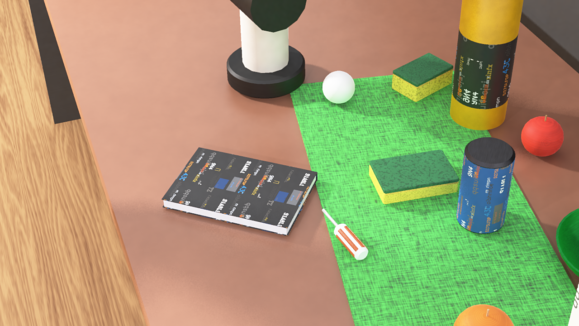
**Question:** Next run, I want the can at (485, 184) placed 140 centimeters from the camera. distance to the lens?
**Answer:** 120.9 centimeters

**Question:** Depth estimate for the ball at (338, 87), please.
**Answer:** 148.4 centimeters

